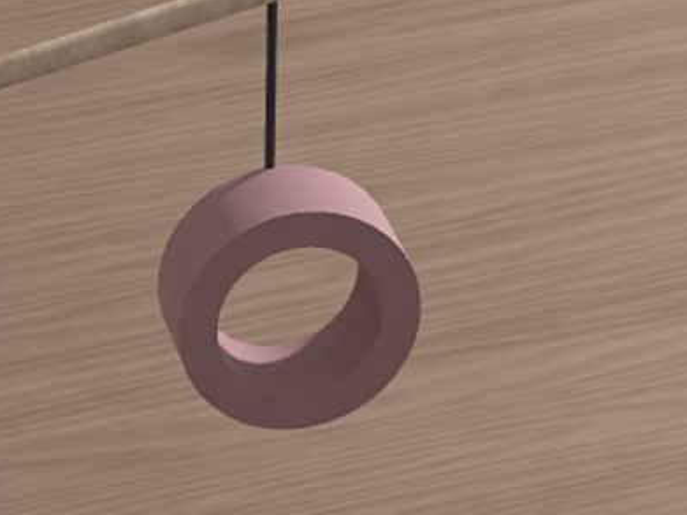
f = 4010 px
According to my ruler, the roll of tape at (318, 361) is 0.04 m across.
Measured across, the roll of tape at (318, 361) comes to 0.04 m.
